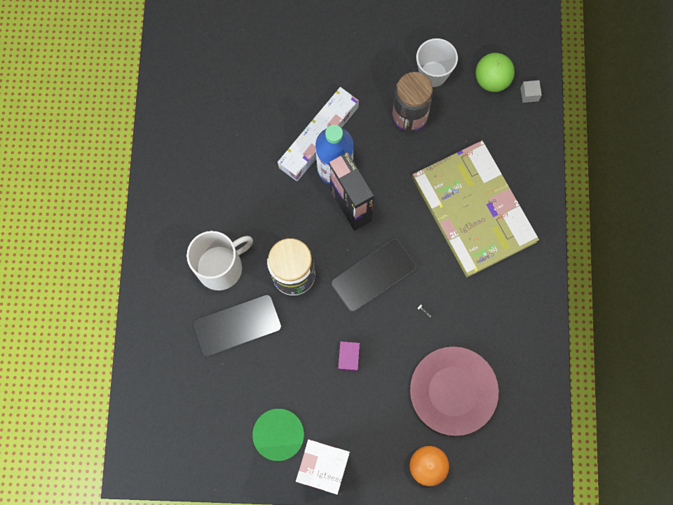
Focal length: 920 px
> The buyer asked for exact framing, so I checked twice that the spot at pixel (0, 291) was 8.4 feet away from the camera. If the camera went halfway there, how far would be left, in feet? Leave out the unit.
4.2
